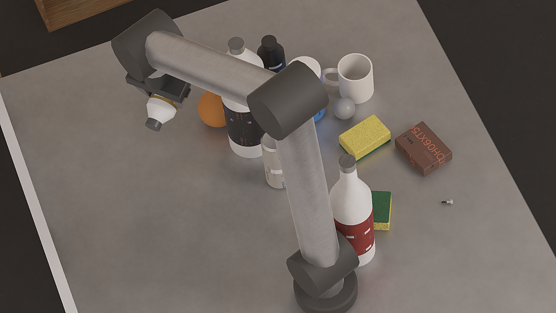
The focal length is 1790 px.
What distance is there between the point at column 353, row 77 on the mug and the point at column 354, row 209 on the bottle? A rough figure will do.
0.5 m
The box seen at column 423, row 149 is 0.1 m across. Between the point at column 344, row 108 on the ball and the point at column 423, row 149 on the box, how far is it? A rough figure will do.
0.2 m
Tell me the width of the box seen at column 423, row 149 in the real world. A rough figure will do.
0.1 m
